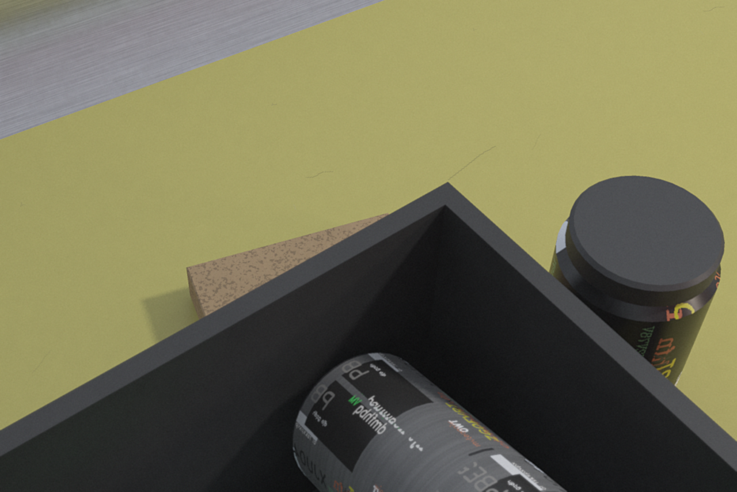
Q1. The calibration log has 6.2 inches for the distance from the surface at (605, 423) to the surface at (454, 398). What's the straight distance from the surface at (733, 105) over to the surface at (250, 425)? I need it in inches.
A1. 24.5

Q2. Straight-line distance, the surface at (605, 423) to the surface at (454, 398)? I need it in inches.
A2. 6.2

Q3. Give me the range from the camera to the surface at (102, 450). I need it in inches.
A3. 23

